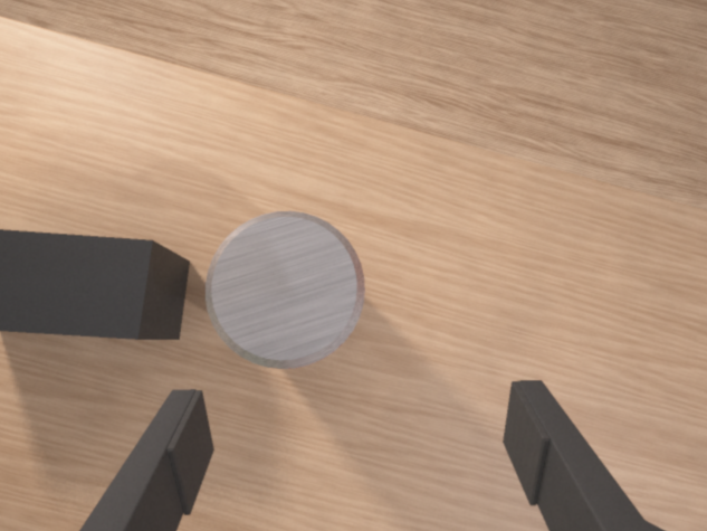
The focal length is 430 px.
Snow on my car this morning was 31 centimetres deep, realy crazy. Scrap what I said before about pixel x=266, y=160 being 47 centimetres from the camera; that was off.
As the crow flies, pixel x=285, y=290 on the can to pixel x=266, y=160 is 15.9 centimetres.
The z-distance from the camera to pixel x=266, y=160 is 32.1 centimetres.
